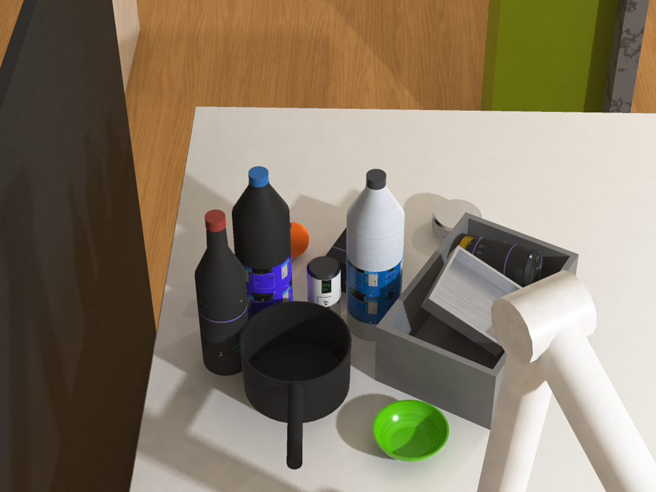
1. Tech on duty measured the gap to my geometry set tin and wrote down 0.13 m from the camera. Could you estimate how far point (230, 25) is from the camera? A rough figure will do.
Around 4.1 m
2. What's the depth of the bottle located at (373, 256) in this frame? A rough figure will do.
Around 2.2 m
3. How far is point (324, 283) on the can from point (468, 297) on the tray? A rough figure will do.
Around 0.2 m
